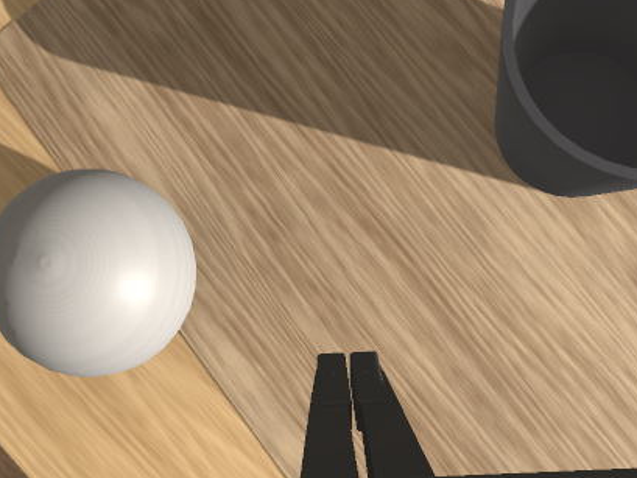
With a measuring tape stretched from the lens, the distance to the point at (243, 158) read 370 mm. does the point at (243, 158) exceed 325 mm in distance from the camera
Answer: Yes
